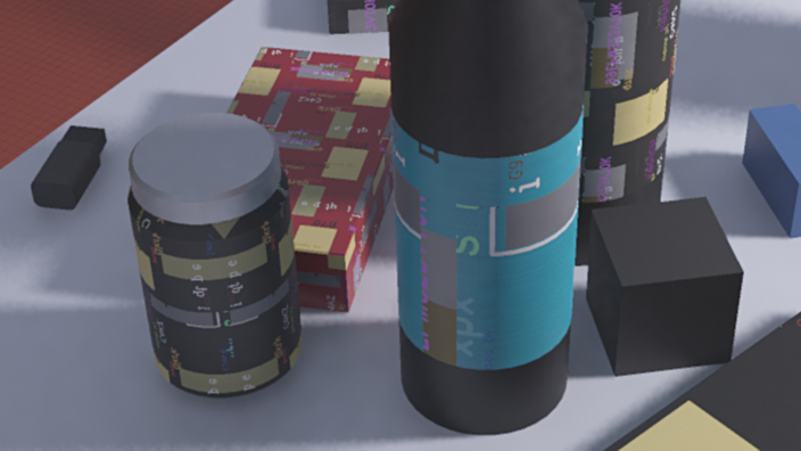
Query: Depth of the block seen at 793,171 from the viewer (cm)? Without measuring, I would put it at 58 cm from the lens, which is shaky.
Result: 74.3
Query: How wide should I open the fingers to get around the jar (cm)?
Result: 6.6
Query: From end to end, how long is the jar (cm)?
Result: 12.7
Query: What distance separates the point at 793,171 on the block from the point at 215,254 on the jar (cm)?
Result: 30
